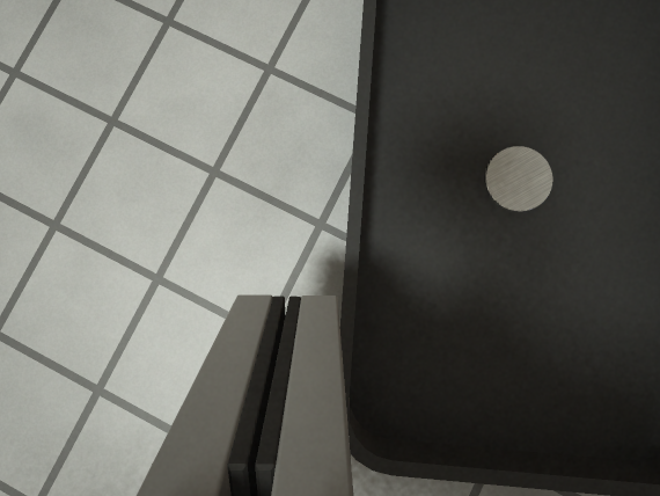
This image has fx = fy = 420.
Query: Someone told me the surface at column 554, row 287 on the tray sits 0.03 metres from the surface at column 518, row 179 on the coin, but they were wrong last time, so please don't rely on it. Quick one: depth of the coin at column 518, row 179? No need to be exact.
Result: 0.14 metres
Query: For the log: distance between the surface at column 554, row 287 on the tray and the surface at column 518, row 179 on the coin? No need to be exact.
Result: 0.04 metres
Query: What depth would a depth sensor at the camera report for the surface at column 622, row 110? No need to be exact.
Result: 0.14 metres
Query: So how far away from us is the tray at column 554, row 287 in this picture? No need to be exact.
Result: 0.13 metres
